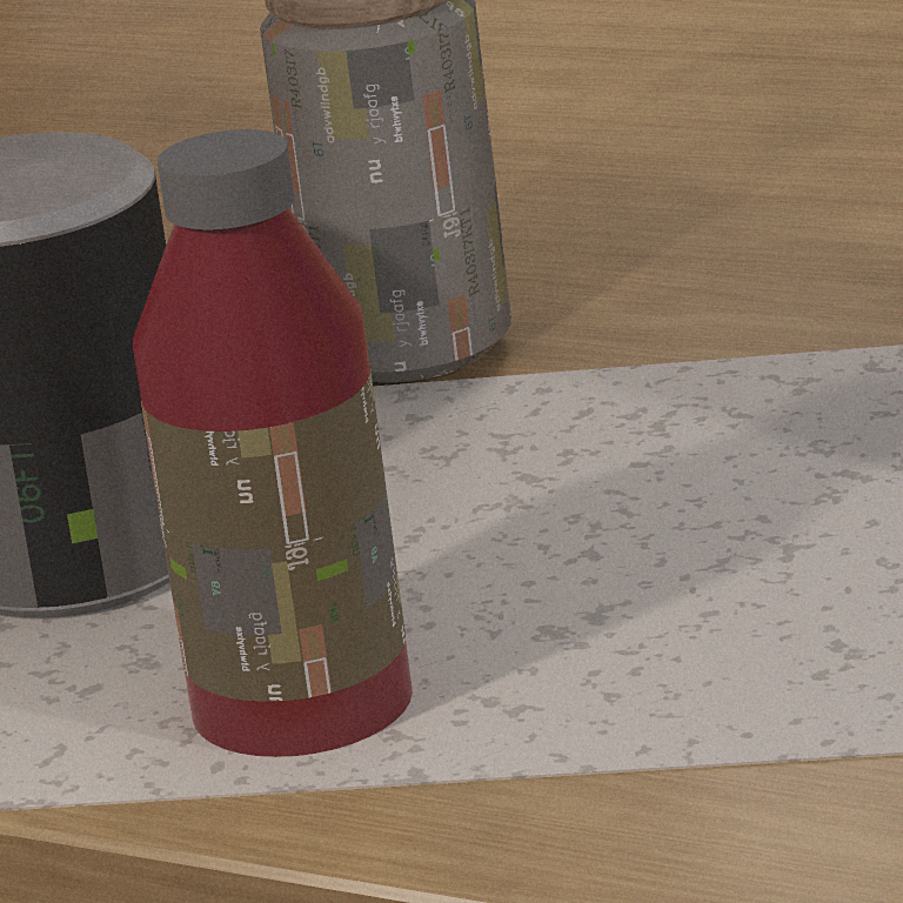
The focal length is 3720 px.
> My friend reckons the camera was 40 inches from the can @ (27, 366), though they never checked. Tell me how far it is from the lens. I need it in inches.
36.8 inches
